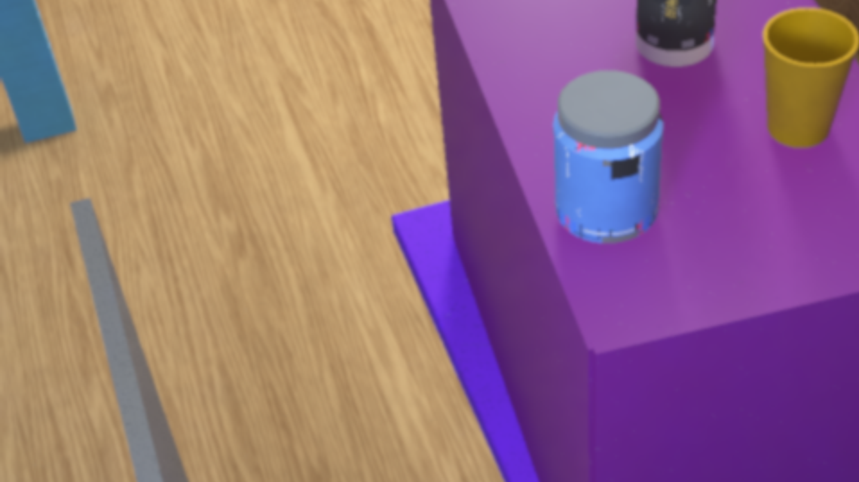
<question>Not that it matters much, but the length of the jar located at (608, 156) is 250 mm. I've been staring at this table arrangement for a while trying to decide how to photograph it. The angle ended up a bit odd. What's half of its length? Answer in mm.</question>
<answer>125 mm</answer>
